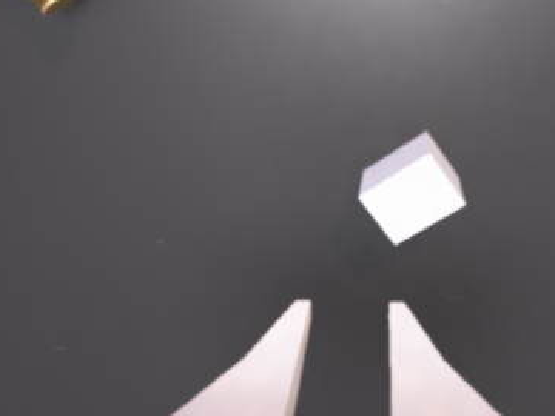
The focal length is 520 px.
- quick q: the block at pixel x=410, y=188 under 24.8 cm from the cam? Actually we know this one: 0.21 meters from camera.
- Yes.
